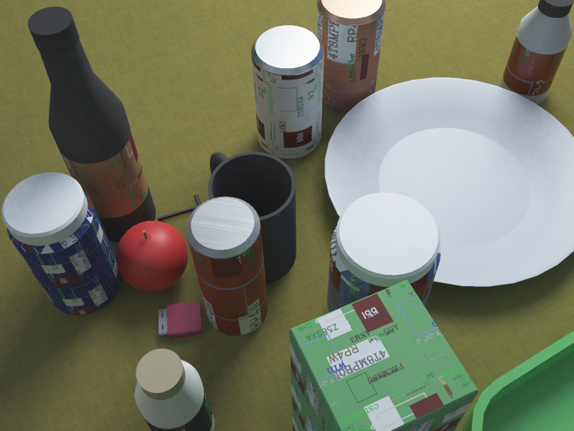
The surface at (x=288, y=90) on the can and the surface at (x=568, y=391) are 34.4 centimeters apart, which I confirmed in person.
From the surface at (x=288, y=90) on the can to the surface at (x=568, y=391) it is 34.4 centimeters.
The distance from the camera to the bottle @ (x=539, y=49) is 64.9 centimeters.
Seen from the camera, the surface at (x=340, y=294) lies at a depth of 48.7 centimeters.
